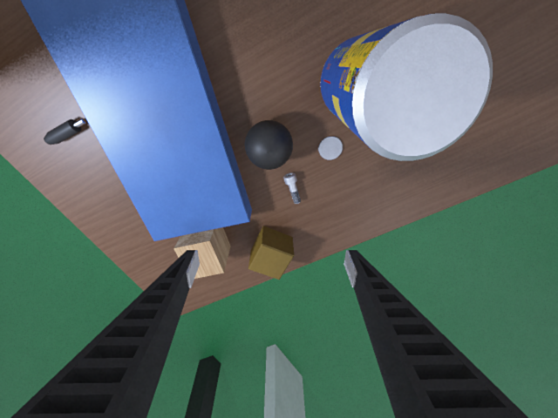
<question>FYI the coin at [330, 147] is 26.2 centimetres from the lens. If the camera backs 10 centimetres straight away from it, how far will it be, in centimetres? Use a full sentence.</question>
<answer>That comes to 36.2 centimetres.</answer>
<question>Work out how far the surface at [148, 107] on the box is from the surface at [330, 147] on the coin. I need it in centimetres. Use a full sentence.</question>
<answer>The straight-line distance between the surface at [148, 107] on the box and the surface at [330, 147] on the coin is 16.3 centimetres.</answer>
